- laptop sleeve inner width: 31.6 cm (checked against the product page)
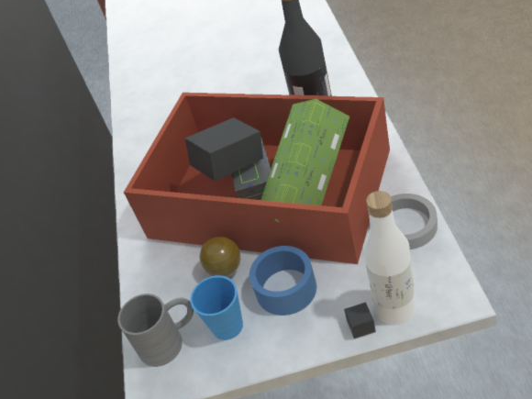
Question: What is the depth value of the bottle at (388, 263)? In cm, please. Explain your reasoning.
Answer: Physical size ≈ 5.7 cm
Edges: (365, 261), (409, 254)
Apparent size = √((409 − 365)² + (261 − 254)²) = 45 px
Focal length ≈ 690 px
Depth = focal length × physical size / apparent size = 690 × 5.7 / 45 = 87.4 cm
